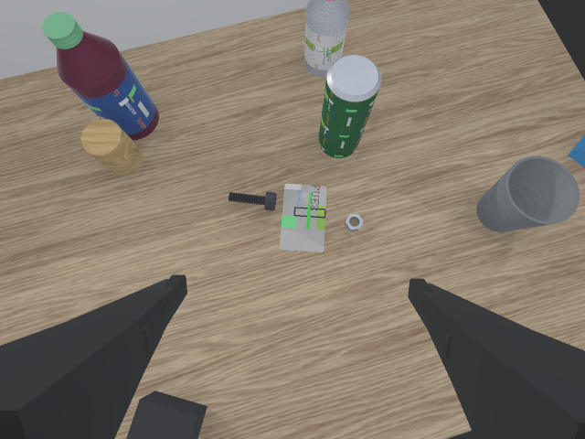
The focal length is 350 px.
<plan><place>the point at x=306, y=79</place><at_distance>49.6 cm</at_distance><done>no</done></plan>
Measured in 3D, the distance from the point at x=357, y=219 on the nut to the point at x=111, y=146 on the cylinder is 29.7 cm.
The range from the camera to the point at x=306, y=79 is 49.1 cm.
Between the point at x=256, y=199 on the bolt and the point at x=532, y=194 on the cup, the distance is 32.4 cm.
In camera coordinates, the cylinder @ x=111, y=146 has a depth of 39.8 cm.
